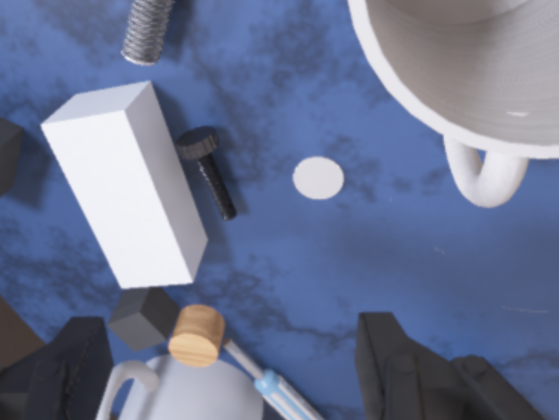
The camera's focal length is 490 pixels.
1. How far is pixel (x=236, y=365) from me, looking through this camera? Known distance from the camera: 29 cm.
29 cm
